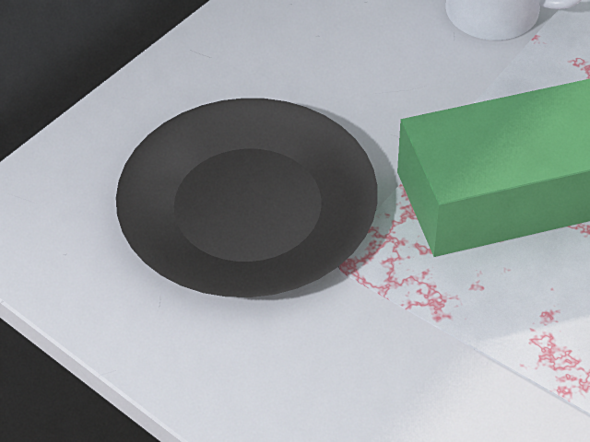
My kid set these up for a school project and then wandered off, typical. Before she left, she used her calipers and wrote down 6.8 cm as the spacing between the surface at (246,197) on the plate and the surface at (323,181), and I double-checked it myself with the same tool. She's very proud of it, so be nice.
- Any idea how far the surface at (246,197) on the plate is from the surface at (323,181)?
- 6.8 cm.
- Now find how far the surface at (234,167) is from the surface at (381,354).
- Approx. 22.9 cm.
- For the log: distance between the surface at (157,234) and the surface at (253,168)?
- Approx. 11.3 cm.
